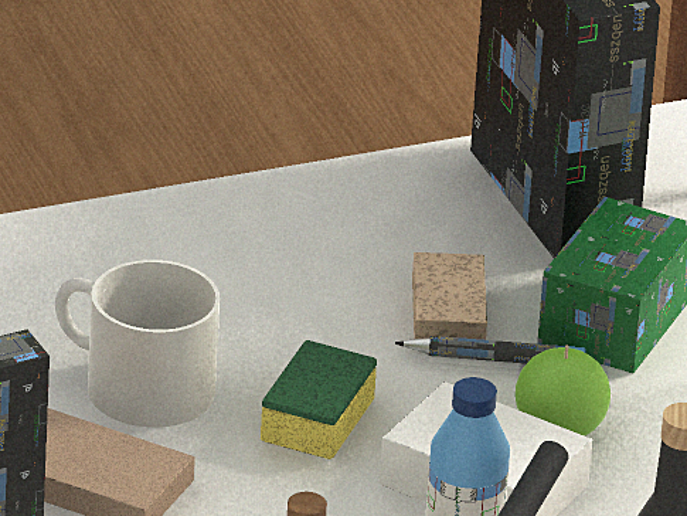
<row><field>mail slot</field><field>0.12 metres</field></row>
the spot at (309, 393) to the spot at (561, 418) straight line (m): 0.18
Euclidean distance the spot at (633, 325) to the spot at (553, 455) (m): 0.3
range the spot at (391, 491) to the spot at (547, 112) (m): 0.37
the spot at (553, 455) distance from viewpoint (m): 5.11
